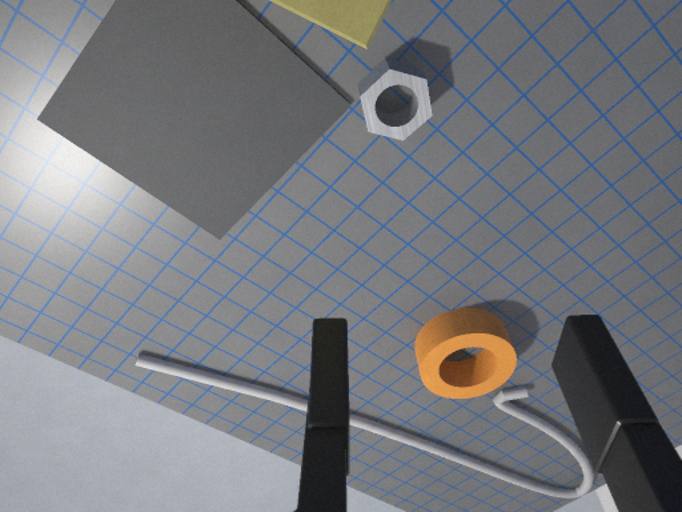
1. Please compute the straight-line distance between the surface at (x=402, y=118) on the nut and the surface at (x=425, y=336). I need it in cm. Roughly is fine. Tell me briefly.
Approximately 13cm.
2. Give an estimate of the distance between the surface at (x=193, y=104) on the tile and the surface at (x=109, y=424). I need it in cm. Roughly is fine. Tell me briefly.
roughly 155cm
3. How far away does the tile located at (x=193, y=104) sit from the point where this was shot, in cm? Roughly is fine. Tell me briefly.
Maybe 22cm.
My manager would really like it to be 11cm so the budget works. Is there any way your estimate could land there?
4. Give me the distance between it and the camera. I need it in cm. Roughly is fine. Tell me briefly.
Depth: 22cm.
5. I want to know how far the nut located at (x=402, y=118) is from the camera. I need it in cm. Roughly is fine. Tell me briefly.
I'd estimate 22cm.
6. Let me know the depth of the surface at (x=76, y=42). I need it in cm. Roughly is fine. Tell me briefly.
Estimated at 20cm.
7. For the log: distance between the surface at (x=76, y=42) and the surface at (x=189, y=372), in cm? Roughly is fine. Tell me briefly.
Somewhere around 18cm.
